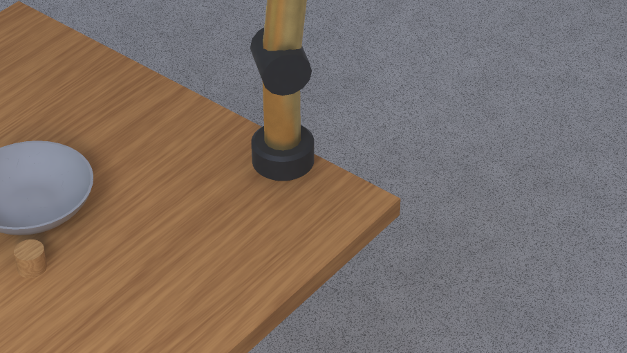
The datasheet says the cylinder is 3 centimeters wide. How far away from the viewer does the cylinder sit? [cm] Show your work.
True span ≈ 3.0 cm (given)
Edge pixels: (15, 261), (45, 255)
Span in pixels = sqrt((45 - 15)^2 + (261 - 255)^2) = 31 px
Focal length ≈ 1410 px
Distance from the camera = focal length * true span / span in pixels = 1410 * 3.0 / 31 = 136.5 cm
